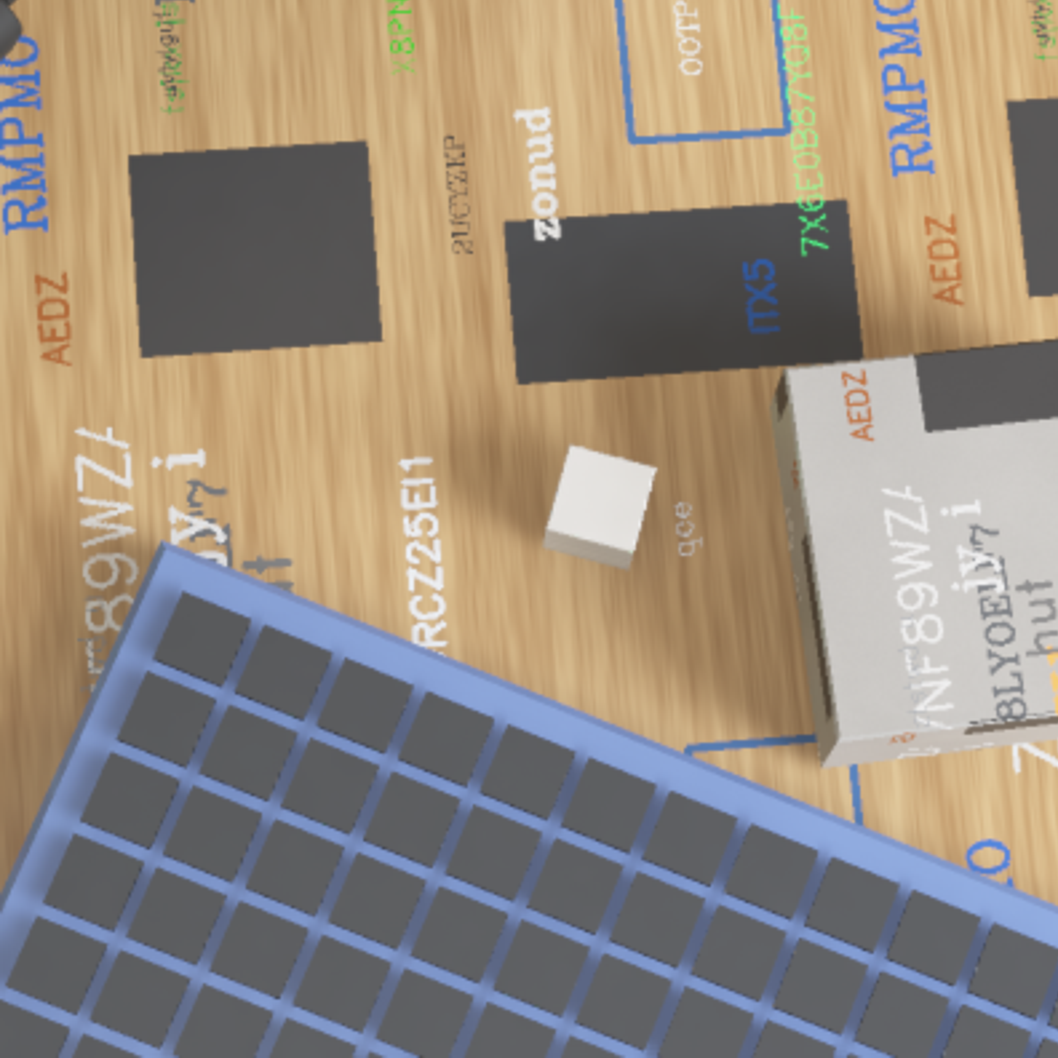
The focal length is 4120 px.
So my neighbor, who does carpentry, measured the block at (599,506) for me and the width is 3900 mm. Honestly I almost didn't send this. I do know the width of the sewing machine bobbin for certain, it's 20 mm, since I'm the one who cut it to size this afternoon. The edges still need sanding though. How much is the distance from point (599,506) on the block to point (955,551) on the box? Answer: roughly 79 mm
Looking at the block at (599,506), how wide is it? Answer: That 3900 mm doesn't fit this picture. I'd estimate 19 mm.
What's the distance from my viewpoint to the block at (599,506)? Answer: Approximately 903 mm.
